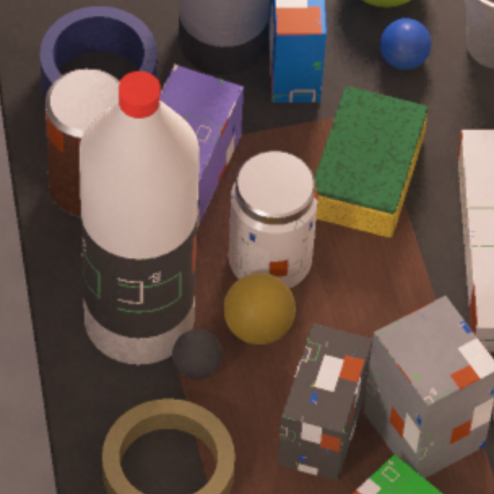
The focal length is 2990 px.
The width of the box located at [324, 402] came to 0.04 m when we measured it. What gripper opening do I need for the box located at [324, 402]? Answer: 0.04 m
